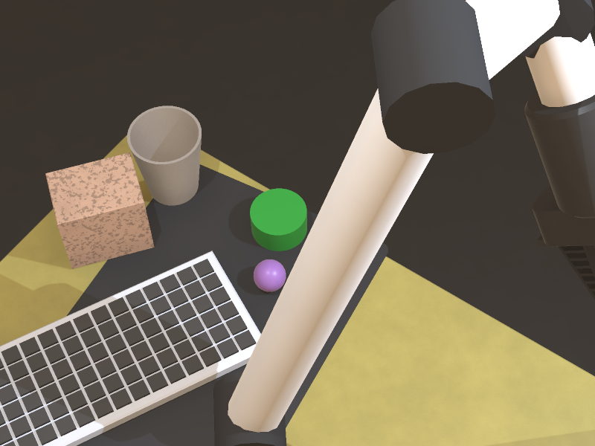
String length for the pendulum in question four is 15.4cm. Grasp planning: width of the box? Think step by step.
Depth ≈ 116.6 cm
Edge pixels: (57, 221), (143, 200)
Size in the image = √((143 − 57)² + (221 − 200)²) = 89 px
Focal length ≈ 1180 px
Physical size = depth × size in the image / focal length = 116.6 × 89 / 1180 = 8.8 cm
